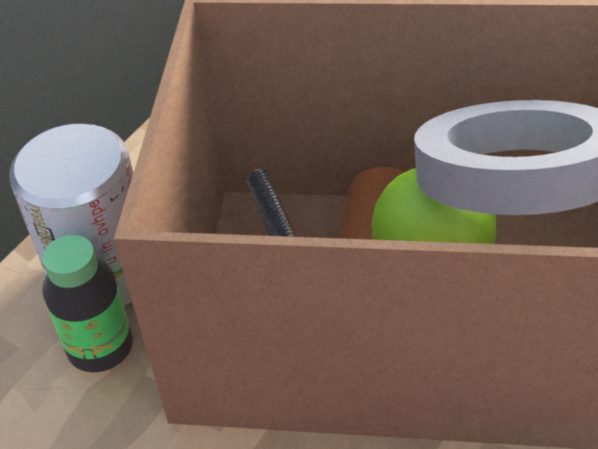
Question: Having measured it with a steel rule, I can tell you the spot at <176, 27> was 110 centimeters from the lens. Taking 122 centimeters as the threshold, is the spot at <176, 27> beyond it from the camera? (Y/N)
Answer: N

